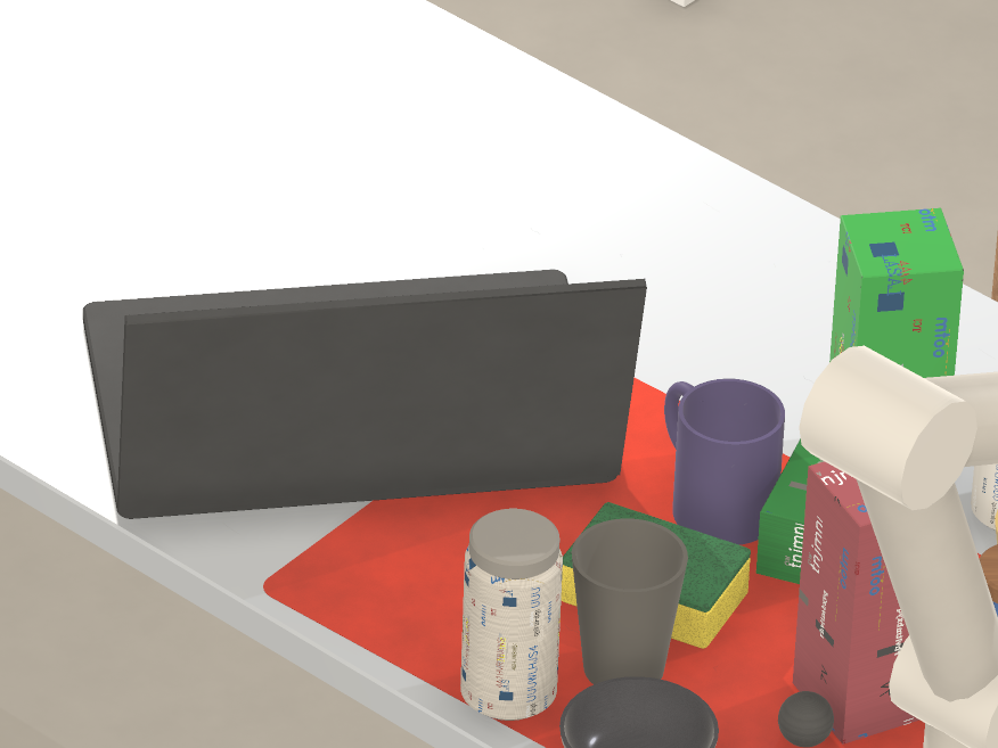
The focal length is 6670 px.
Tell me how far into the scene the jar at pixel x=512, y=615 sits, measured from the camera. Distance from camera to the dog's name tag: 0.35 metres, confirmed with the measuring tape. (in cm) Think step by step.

Physical span ≈ 14.6 cm
Opposite edges: (508, 720), (515, 509)
Apparent span = √((515 − 508)² + (720 − 509)²) = 211 px
Depth = focal length × physical span / apparent span = 6670 × 14.6 / 211 = 461.5 cm
